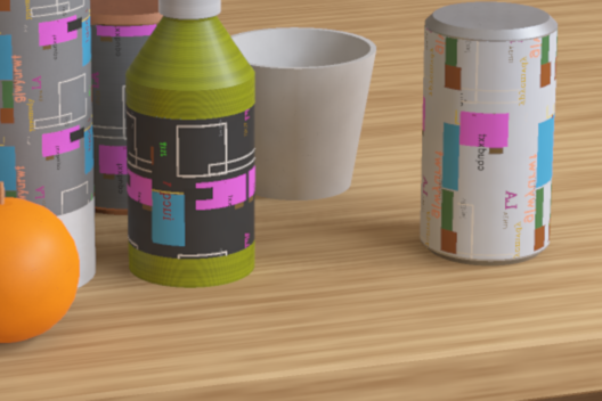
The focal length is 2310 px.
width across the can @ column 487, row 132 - 0.065 m
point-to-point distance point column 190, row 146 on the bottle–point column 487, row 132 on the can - 0.147 m
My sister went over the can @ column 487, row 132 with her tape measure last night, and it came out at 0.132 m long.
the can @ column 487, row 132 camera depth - 1.132 m
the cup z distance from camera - 1.231 m
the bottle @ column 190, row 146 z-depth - 1.107 m
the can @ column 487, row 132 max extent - 0.132 m
